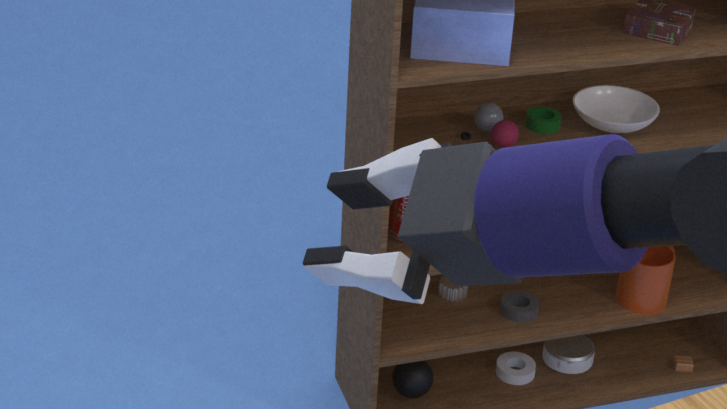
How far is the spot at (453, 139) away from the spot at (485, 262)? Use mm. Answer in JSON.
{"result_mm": 1289}

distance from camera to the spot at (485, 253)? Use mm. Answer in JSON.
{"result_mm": 659}

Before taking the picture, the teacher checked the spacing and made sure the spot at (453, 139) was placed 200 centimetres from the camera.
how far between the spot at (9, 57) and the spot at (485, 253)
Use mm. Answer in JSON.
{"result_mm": 2781}

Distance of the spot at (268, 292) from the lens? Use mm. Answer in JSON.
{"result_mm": 2479}

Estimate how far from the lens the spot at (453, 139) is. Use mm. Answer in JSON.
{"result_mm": 2000}

